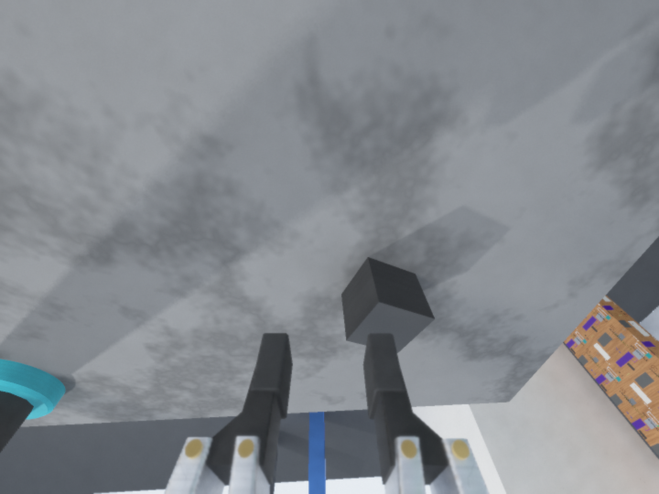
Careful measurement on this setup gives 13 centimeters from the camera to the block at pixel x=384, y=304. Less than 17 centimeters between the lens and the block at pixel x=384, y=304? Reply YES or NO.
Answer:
YES
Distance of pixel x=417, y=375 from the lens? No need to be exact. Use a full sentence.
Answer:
Relative to the camera, pixel x=417, y=375 sits at a depth of 24 centimeters.
